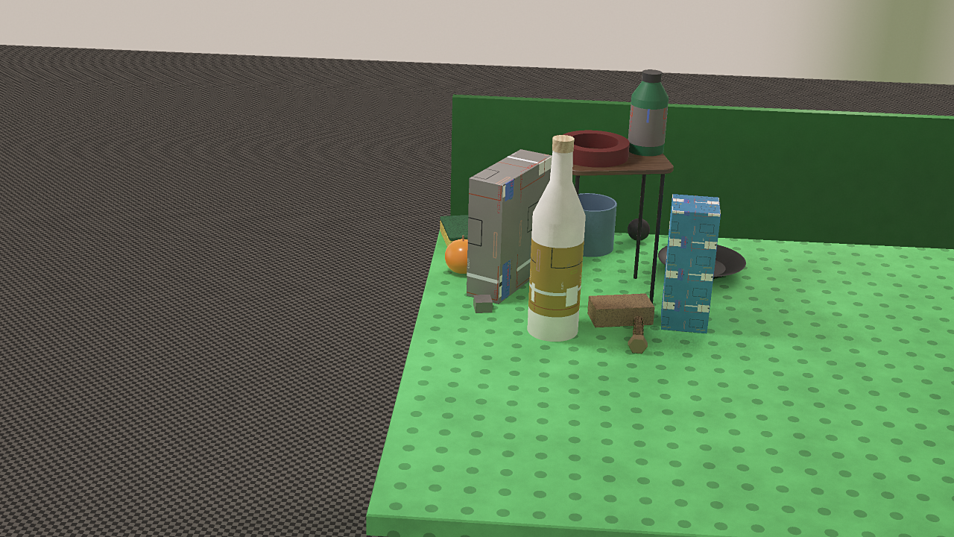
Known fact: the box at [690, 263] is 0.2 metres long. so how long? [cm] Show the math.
True size: about 20.0 cm (given)
There's nothing to calculate: the length is 20.0 cm.
